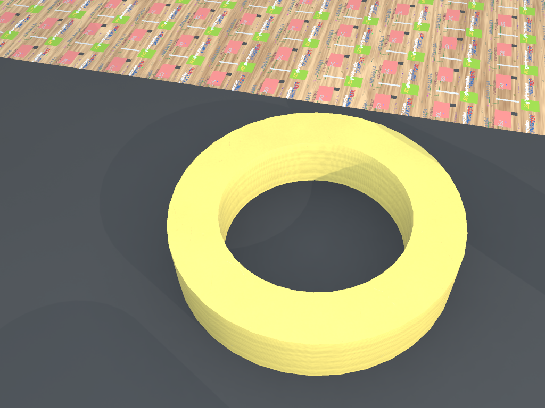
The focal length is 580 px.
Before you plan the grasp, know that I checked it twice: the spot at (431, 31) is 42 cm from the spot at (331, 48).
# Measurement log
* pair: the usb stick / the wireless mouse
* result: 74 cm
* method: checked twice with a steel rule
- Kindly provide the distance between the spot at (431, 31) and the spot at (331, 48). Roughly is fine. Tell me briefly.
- It's 42 cm.
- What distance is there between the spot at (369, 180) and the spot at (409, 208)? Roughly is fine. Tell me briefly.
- Straight line: 4 cm.
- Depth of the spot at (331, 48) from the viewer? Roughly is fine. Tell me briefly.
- It's 228 cm away.
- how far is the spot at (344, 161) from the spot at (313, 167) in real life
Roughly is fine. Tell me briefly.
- 2 cm
